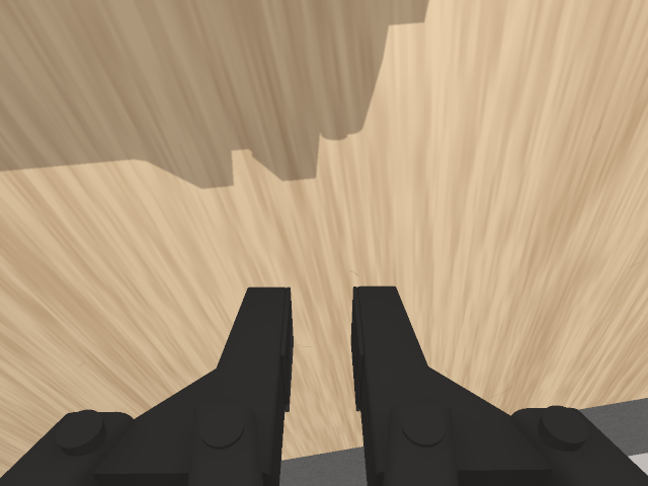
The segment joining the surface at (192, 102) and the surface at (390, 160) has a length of 4.1cm.
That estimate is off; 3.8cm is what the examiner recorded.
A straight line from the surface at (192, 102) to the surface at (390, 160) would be 3.8cm long.
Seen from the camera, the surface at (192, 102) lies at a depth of 7.5cm.
